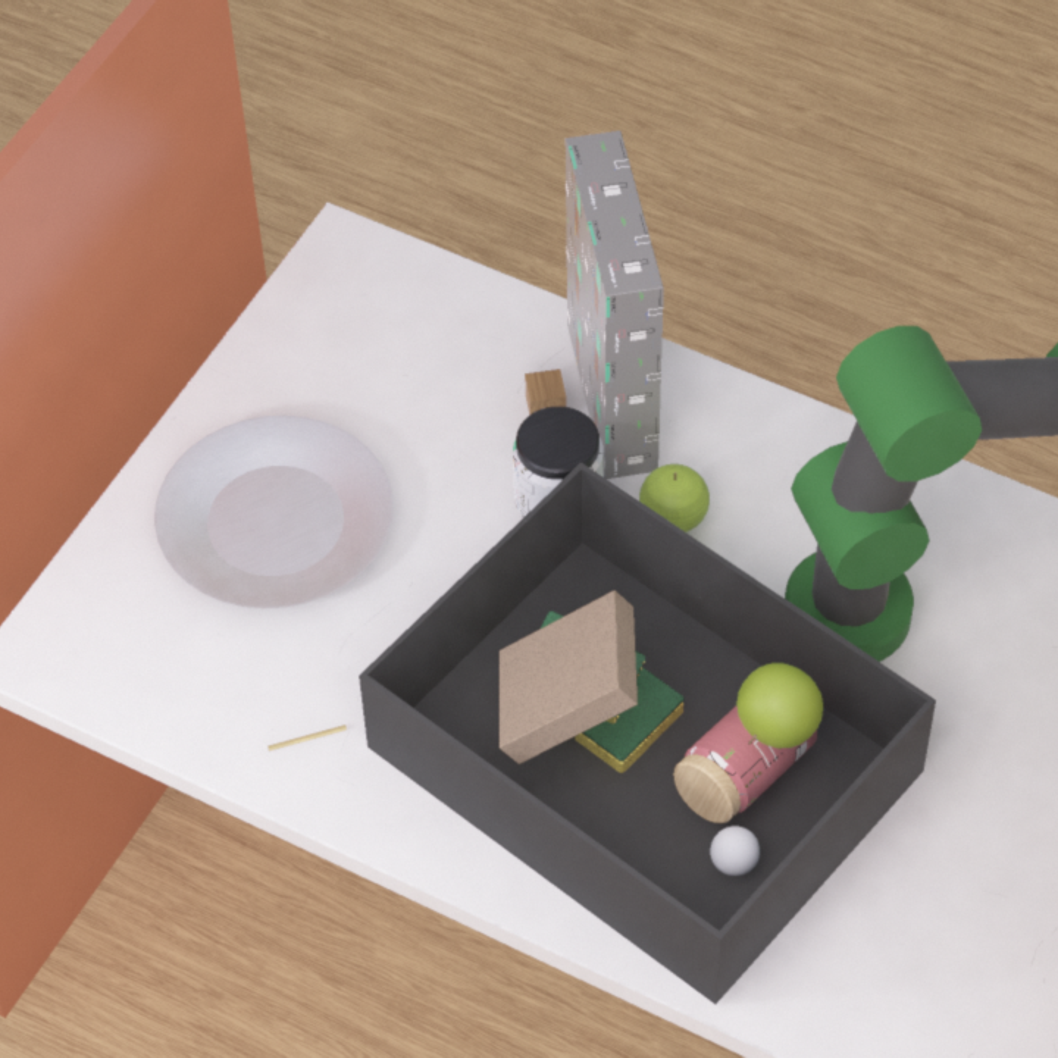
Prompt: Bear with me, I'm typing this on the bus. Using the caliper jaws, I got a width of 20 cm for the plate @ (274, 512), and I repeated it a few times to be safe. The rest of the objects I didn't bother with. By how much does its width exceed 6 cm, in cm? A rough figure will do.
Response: 14 cm

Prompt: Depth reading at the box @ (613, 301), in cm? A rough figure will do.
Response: approx. 234 cm

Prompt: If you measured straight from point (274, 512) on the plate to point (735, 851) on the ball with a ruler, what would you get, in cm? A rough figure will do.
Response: approx. 52 cm

